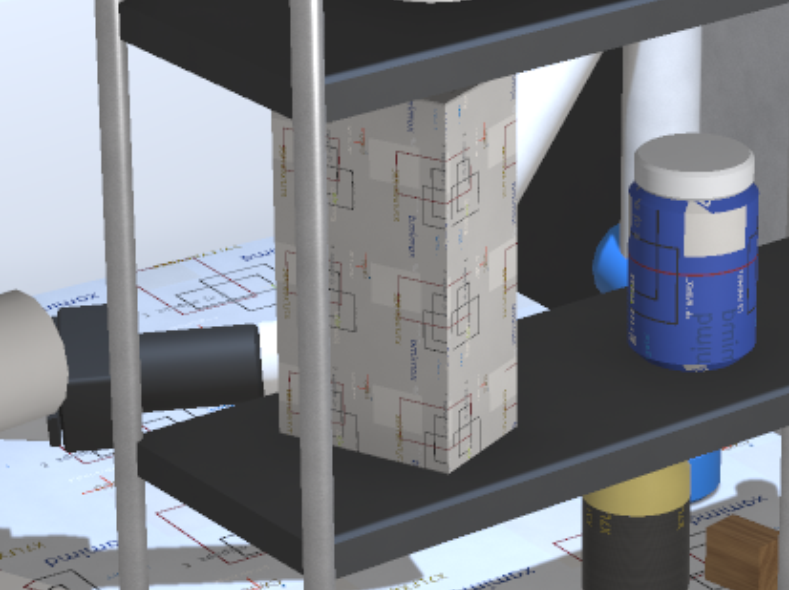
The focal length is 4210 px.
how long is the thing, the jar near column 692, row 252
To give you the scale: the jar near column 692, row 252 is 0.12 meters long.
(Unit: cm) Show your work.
True size = 12.0 cm (your figure)
Answer: 12.0 cm
